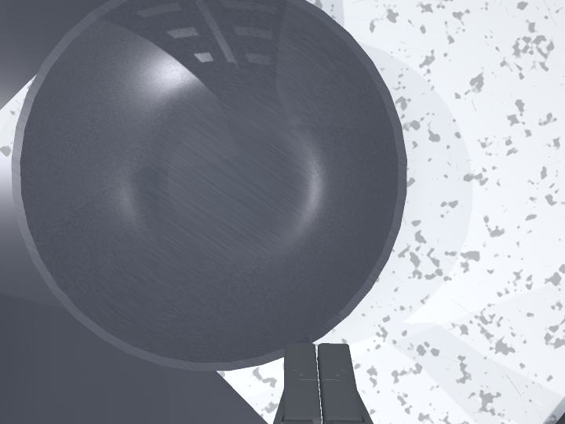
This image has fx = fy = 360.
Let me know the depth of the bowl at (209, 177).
around 16.2 cm
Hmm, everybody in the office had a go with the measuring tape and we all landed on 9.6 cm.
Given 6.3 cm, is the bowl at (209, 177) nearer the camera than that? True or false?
false
